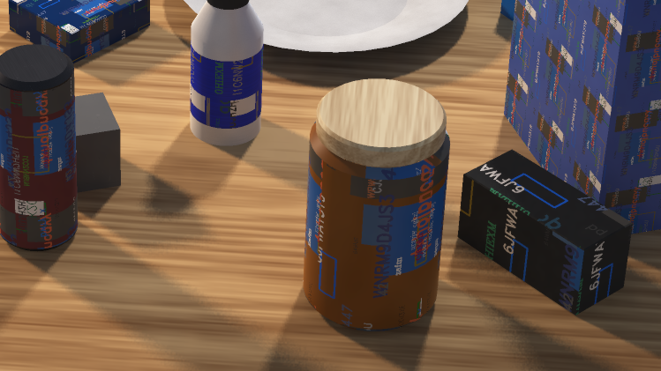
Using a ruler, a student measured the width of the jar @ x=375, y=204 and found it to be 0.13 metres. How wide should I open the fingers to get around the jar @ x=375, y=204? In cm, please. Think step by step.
Physical size ≈ 13.0 cm, as given
There's nothing to calculate: the width is 13.0 cm.
